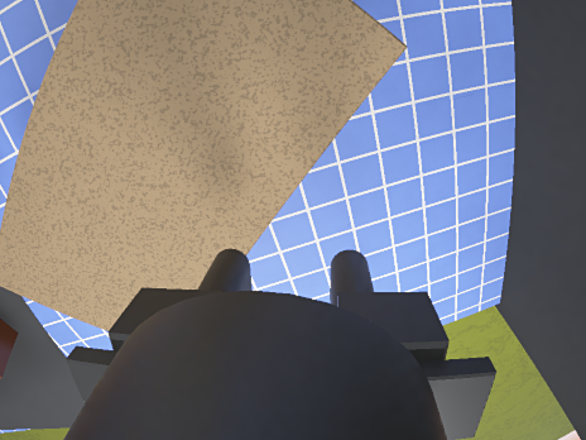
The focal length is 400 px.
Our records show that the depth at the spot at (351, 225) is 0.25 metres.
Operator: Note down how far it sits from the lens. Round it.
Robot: 0.25 metres
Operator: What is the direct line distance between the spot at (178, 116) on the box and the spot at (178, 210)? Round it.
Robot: 0.04 metres
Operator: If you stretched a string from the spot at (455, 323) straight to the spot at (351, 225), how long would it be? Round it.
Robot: 1.53 metres
